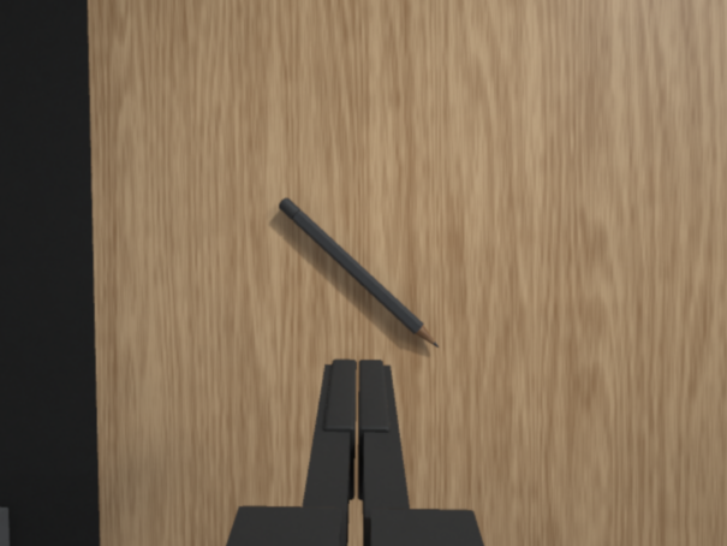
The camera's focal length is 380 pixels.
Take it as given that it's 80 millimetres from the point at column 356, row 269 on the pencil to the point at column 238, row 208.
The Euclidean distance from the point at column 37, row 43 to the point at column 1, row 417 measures 1193 millimetres.
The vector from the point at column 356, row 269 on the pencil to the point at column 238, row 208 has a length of 80 millimetres.
